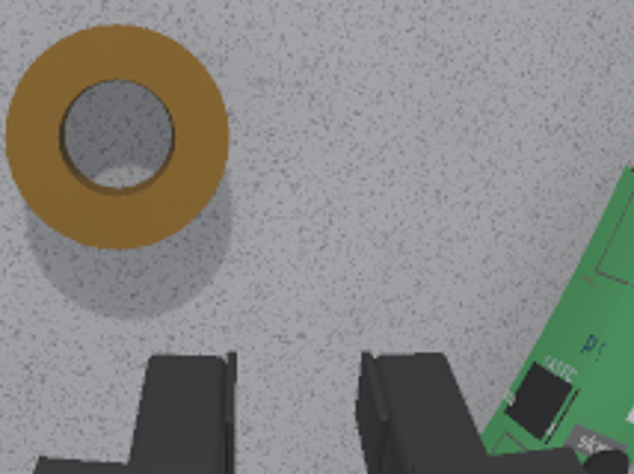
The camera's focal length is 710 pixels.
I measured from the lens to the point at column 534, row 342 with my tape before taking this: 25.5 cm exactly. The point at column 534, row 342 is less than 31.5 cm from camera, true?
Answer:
yes
